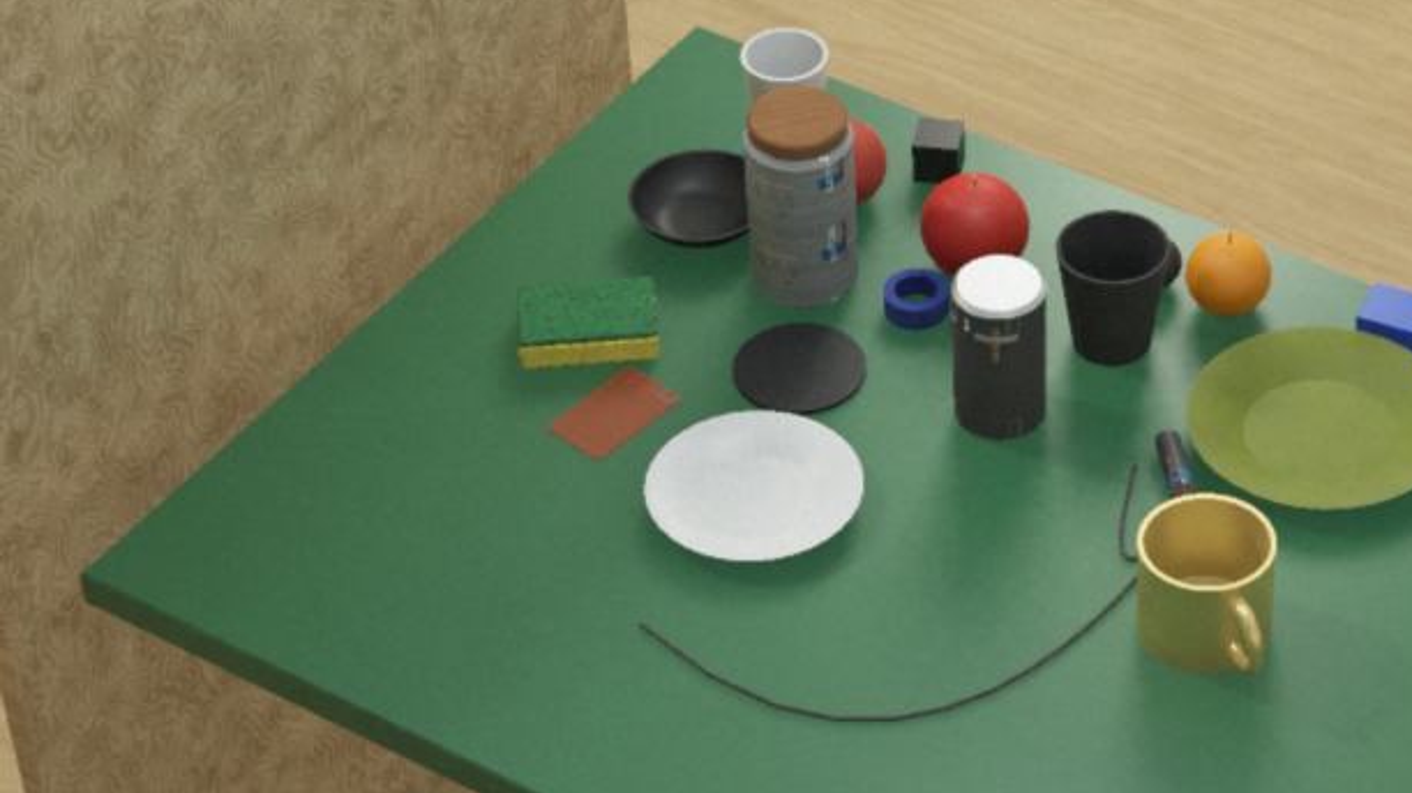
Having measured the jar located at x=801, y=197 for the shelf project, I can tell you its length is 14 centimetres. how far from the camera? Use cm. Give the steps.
Actual span = 14.0 cm (from the question)
Opposite edges: (795, 86), (806, 307)
Span in pixels = sqrt((806 - 795)^2 + (307 - 86)^2) = 221 px
Focal length ≈ 4190 px
Distance from the camera = focal length * actual span / span in pixels = 4190 * 14.0 / 221 = 265.4 cm
